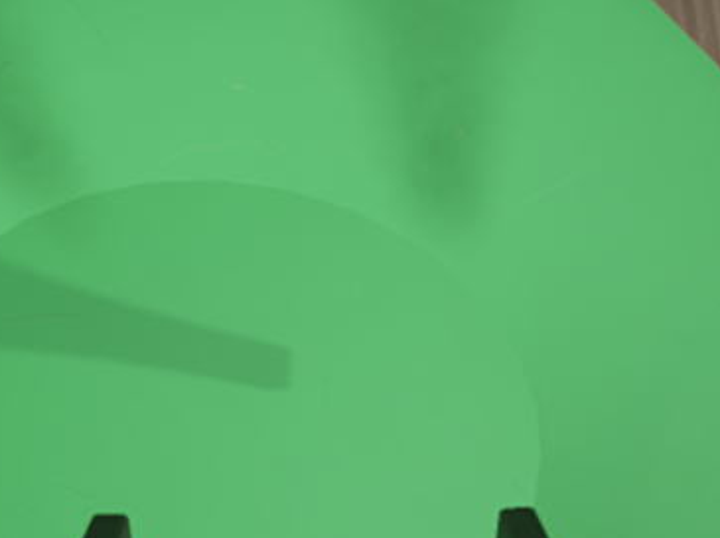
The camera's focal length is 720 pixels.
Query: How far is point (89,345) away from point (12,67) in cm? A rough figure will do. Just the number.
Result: 6
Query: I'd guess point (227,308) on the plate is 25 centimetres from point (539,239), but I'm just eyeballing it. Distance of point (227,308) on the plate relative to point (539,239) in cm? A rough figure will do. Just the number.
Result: 6
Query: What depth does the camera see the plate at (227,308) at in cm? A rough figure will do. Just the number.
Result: 14
